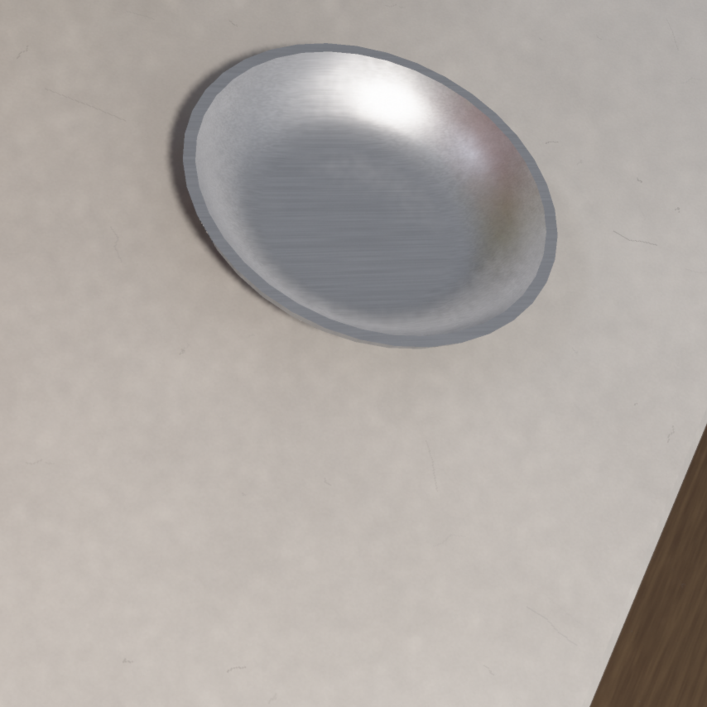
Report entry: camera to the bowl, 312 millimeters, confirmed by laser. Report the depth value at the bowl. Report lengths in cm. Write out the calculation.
Depth ≈ 31.2 cm (given)
No estimate is needed, so the answer is 31.2 cm.
